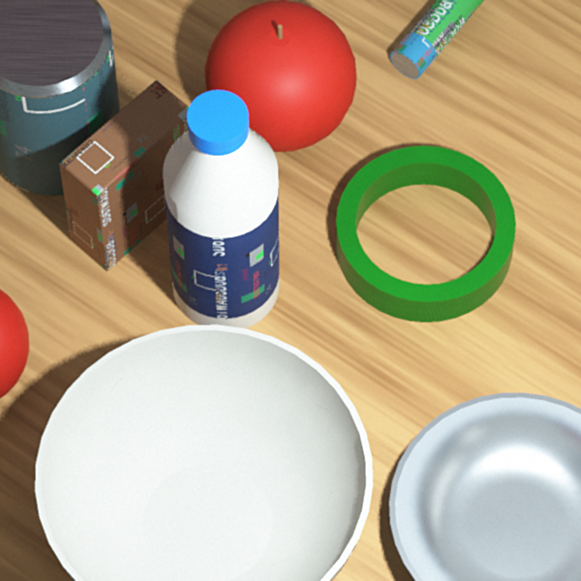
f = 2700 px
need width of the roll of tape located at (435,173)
10 cm.
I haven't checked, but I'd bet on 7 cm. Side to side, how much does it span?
10 cm.
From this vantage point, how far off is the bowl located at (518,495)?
140 cm.
